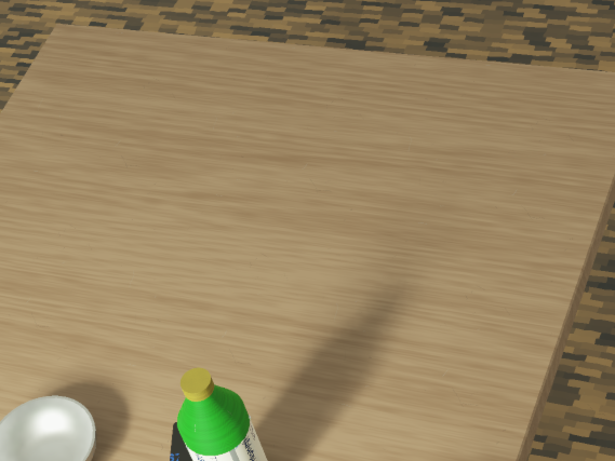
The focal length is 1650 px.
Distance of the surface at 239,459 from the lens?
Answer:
About 5.2 feet.
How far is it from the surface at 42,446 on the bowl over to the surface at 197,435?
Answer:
About 0.9 feet.
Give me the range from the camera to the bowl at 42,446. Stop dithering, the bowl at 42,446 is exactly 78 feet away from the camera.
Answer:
It looks closer to 5.8 feet, so I'd double-check that 78 feet.
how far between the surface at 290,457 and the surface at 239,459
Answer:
About 0.4 feet.
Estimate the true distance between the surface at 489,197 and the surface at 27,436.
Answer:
About 1.9 feet.
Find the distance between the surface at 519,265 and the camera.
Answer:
About 5.9 feet.
